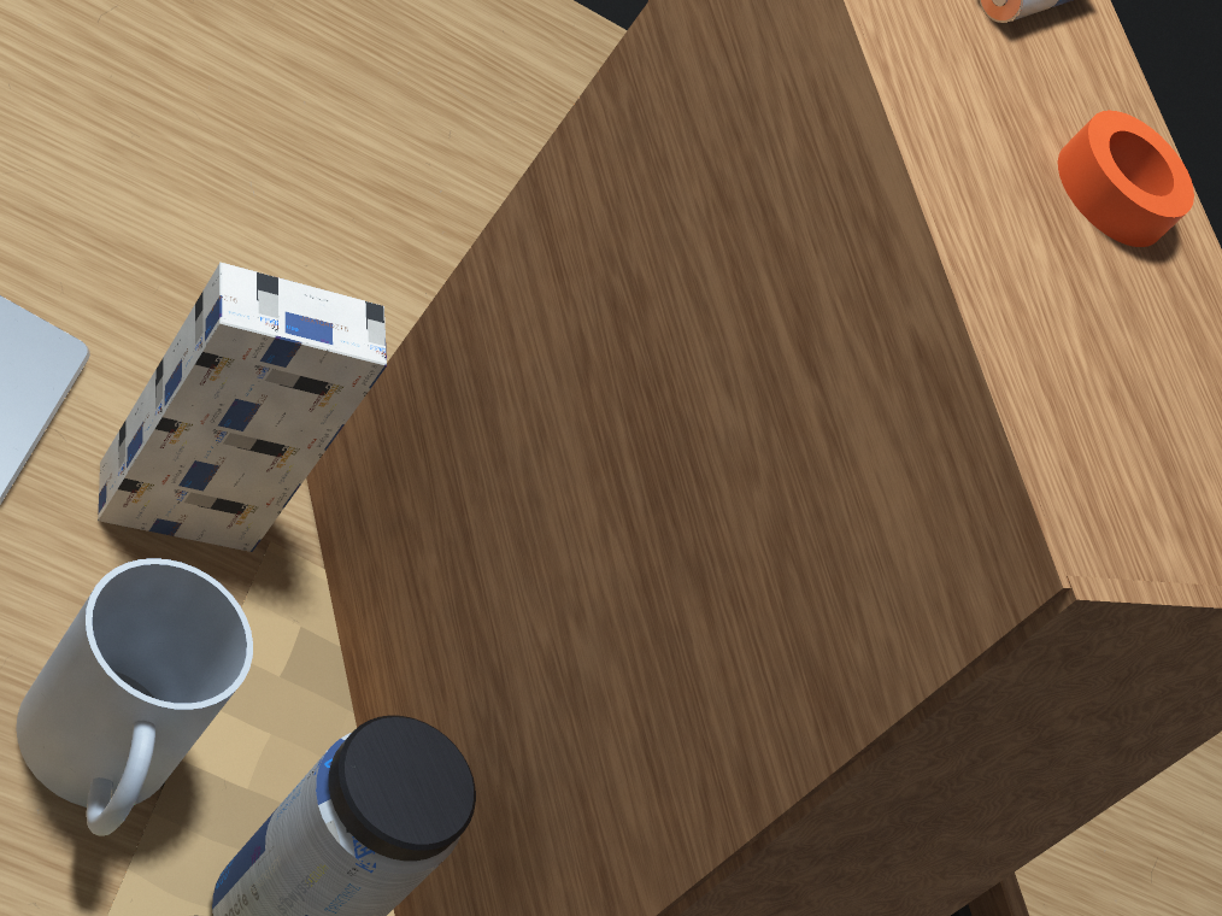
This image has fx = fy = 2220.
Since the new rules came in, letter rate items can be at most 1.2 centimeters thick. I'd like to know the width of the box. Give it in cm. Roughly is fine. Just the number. 9
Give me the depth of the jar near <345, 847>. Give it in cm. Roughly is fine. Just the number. 95
